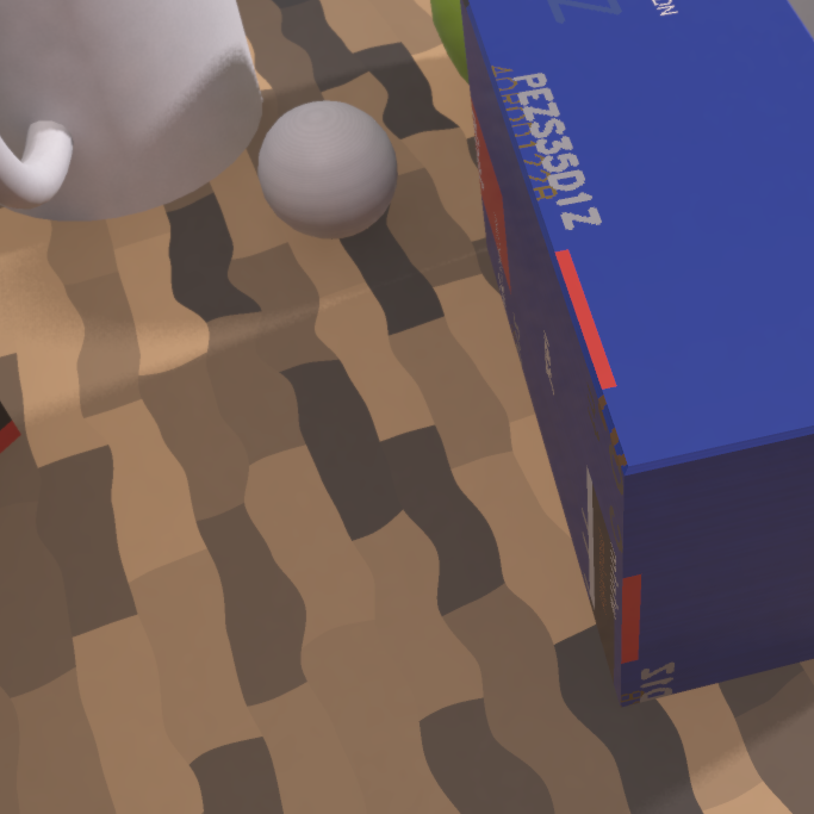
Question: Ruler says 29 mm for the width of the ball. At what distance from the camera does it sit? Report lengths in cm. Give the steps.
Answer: Real span ≈ 2.9 cm (from the question)
Edges: (259, 170), (397, 170)
Span in pixels = 397 − 259 = 138 px
Focal length ≈ 1180 px
Distance = focal length × real span / span in pixels = 1180 × 2.9 / 138 = 24.8 cm
